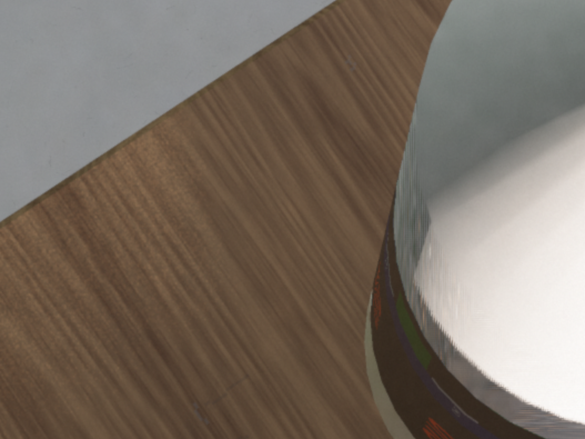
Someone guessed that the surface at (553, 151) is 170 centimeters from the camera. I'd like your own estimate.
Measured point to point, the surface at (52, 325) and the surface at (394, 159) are 9.5 centimeters apart.
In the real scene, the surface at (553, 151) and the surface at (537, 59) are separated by 1.5 centimeters, point to point.
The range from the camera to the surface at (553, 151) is 40.2 centimeters.
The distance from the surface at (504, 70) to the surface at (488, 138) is 1.1 centimeters.
